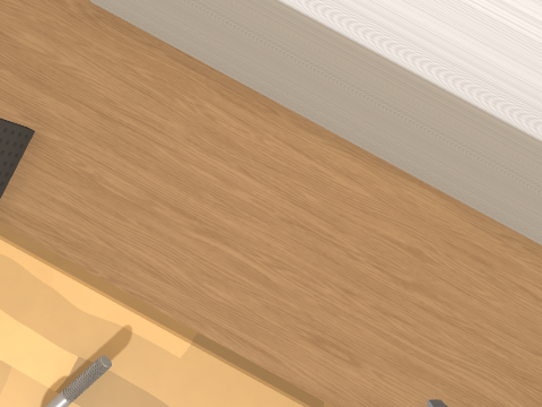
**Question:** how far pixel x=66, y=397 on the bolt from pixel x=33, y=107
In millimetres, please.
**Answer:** 910 mm

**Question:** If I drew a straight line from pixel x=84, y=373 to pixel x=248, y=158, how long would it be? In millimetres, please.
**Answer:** 741 mm

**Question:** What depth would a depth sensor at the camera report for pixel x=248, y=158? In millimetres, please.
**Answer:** 1039 mm

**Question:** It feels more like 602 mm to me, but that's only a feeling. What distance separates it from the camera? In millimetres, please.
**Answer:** 1039 mm

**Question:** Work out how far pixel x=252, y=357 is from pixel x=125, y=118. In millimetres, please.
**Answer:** 630 mm

